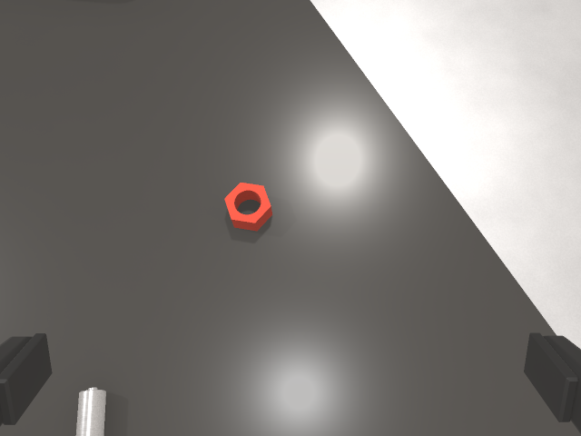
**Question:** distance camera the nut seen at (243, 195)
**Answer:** Roughly 26.1 centimeters from the viewpoint.

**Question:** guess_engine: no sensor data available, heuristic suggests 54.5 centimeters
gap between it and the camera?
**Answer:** Somewhere near 26.1 centimeters.

